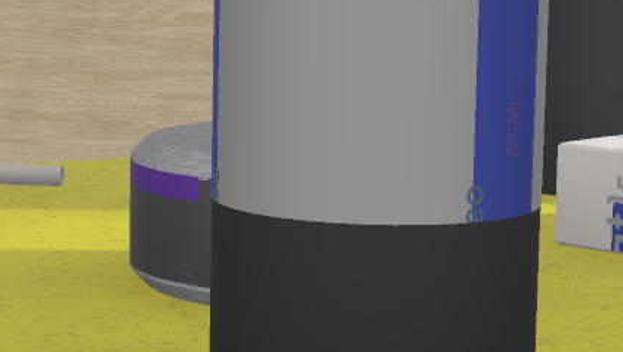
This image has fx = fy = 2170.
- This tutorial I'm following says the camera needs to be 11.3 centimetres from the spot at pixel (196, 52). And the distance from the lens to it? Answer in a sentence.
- That's 377.4 centimetres.
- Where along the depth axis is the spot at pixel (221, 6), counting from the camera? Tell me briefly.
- Maybe 38.3 centimetres.
